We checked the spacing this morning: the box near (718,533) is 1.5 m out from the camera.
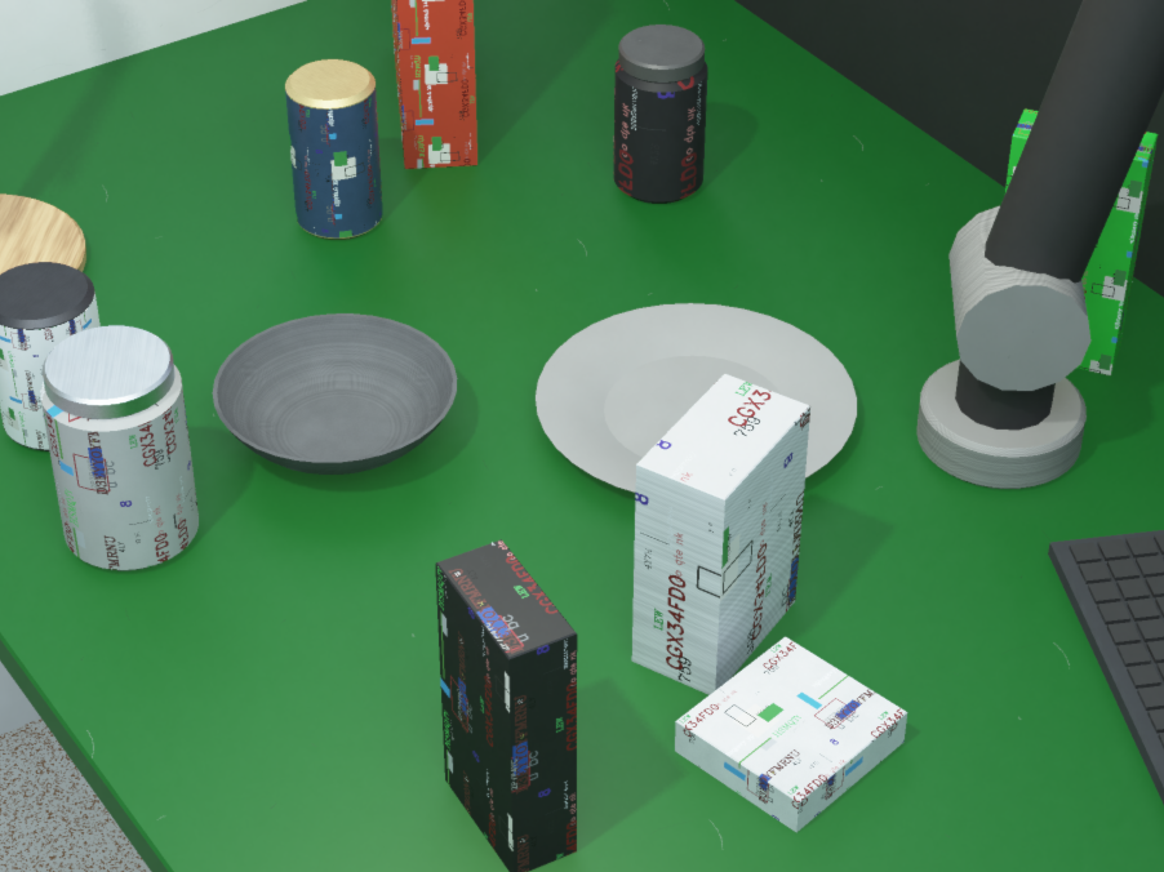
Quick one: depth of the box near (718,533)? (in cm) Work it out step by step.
Depth ~ 150.0 cm (your figure)
There's nothing to calculate: the depth is 150.0 cm.
